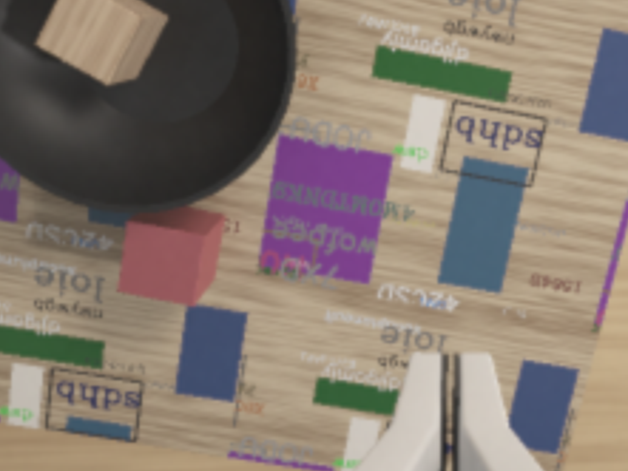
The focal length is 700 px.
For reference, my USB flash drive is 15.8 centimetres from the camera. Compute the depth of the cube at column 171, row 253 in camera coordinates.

About 28.8 centimetres.

